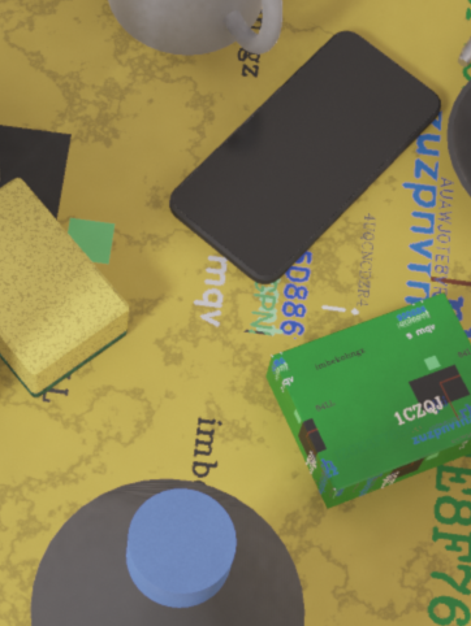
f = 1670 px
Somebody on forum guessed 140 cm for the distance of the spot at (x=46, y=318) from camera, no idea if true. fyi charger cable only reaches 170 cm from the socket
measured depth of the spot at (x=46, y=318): 78.6 cm
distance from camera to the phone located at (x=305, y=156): 86.4 cm
